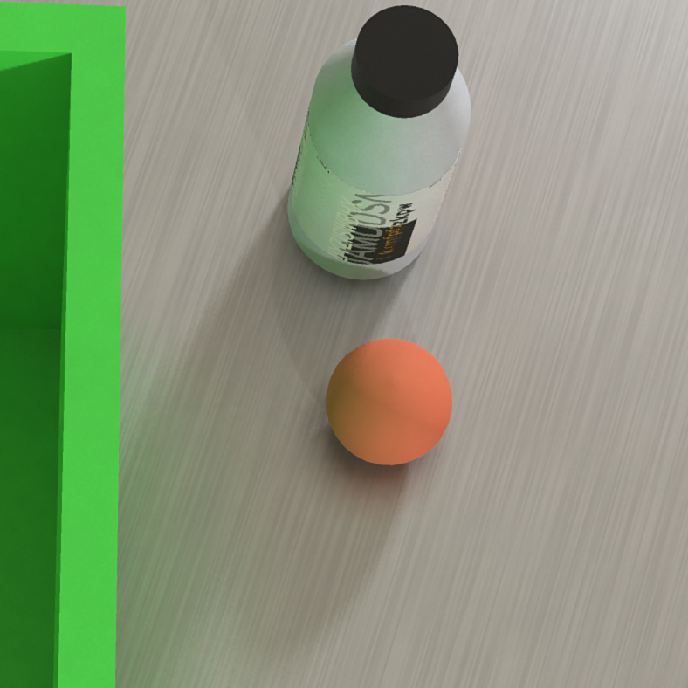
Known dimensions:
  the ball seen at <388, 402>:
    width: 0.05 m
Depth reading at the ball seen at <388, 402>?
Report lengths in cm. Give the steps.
True span ~ 5.0 cm (given)
Edges: (332, 430), (445, 373)
Span in the image = sqrt((445 - 332)**2 + (430 - 373)**2) = 127 px
Focal length ~ 3040 px
Distance from the camera = focal length * true span / span in the image = 3040 * 5.0 / 127 = 119.7 cm
